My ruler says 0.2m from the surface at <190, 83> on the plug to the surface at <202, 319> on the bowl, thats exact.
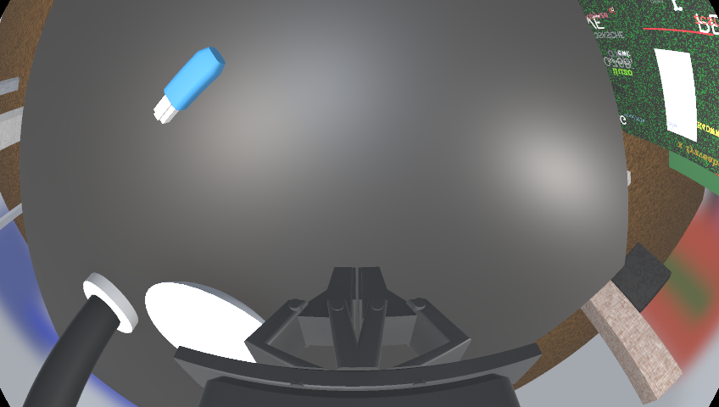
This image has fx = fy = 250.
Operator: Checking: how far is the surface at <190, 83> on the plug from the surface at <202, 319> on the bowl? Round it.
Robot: 0.2m
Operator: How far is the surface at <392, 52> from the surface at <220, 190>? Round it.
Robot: 0.12m
